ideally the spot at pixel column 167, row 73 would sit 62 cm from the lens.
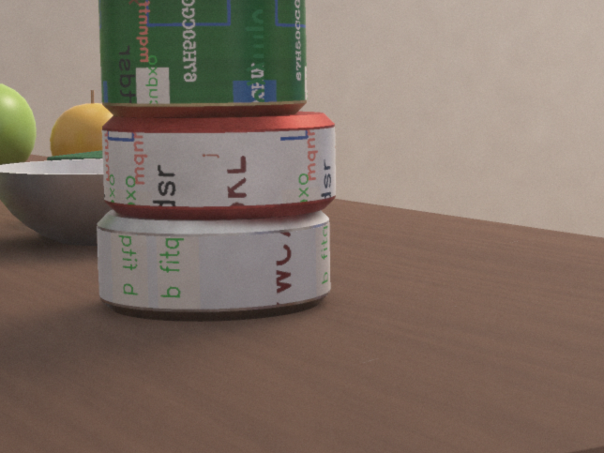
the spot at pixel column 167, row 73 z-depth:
50 cm.
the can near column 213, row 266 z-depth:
50.1 cm.
